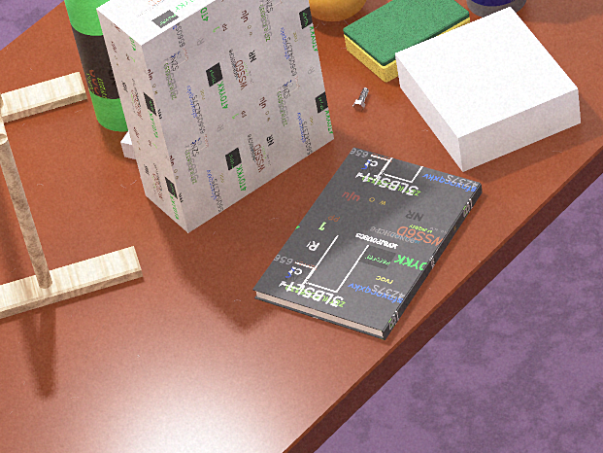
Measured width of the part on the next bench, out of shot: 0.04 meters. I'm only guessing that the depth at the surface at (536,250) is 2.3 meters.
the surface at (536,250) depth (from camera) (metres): 3.13
